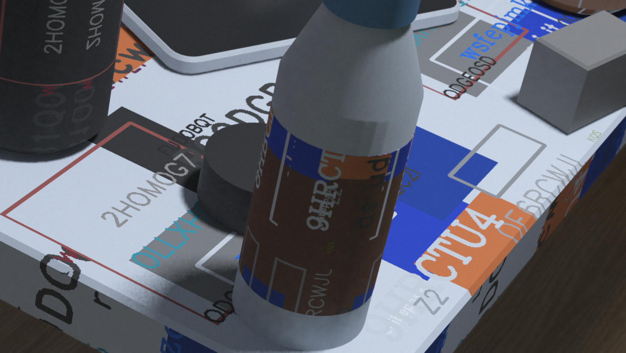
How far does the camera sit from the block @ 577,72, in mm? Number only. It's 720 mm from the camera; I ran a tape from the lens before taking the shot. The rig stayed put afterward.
720
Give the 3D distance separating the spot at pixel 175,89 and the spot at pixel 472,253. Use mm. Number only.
141
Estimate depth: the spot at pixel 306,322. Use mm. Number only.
581
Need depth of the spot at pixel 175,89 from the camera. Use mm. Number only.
707
